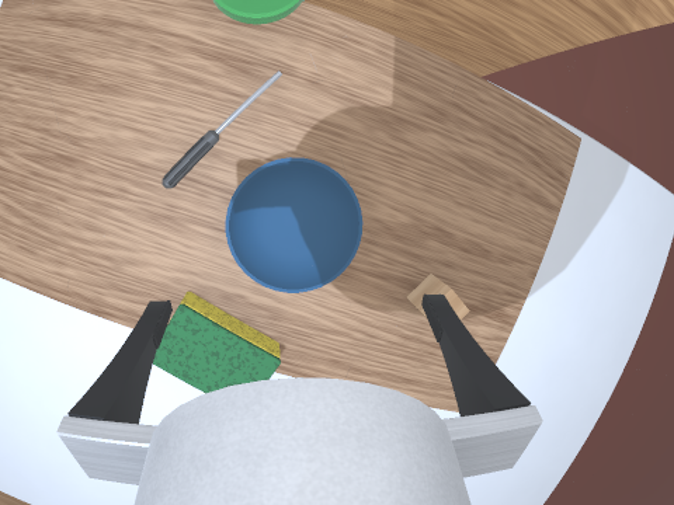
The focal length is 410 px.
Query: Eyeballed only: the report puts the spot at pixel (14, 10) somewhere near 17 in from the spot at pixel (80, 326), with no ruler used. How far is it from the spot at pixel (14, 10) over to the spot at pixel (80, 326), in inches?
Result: about 13.1 in
